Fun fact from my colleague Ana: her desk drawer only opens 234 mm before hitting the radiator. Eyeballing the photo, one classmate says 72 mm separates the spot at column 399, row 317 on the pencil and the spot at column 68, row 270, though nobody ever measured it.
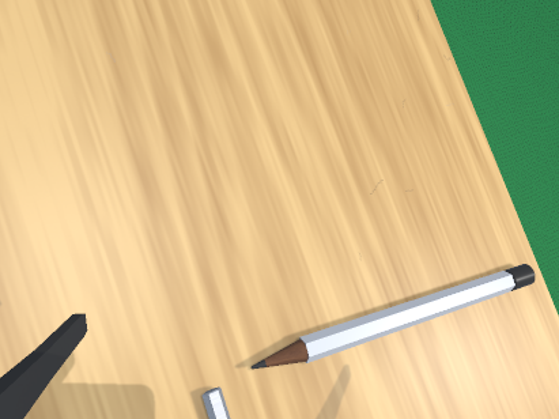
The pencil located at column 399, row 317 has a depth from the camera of 229 mm.
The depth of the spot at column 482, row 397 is 245 mm.
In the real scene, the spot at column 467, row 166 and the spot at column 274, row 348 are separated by 128 mm, point to point.
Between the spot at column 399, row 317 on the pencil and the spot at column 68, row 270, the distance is 125 mm.
